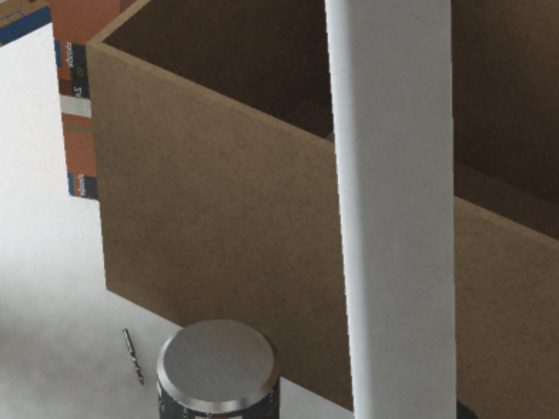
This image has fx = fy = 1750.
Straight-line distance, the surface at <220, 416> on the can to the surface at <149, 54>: 25.8 centimeters.
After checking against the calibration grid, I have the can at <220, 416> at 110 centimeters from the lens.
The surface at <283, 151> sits 111.8 centimeters from the camera.
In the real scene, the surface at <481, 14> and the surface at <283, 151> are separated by 27.8 centimeters, point to point.
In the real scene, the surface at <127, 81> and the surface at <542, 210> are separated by 39.4 centimeters, point to point.
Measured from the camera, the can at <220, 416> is 110 centimeters away.
